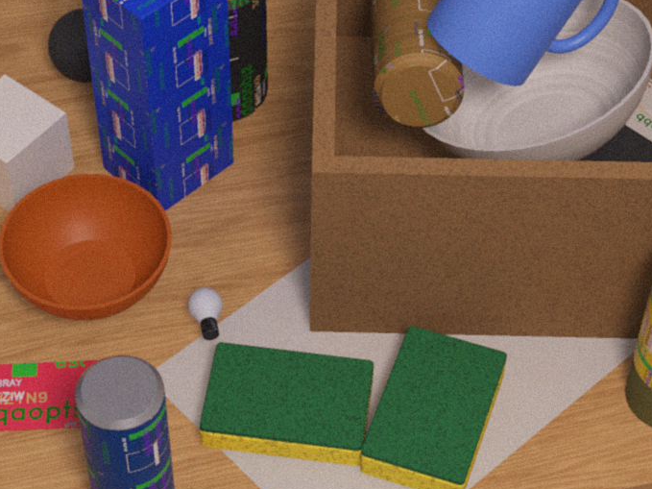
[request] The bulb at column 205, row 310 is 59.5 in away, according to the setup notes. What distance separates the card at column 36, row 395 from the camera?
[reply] 58.4 in.
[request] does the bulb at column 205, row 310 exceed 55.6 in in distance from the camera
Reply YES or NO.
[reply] YES.
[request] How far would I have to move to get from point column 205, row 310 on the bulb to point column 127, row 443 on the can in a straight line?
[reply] Straight line: 9.5 in.
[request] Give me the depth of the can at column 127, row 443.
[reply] It's 50.8 in away.
